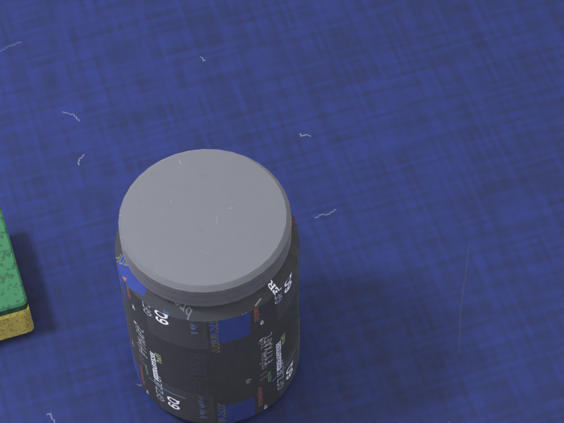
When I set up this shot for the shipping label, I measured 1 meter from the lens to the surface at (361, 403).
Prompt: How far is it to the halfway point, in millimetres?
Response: 500 millimeters

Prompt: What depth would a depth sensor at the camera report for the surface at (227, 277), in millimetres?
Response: 871 millimeters

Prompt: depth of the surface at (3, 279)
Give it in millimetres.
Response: 1010 millimeters

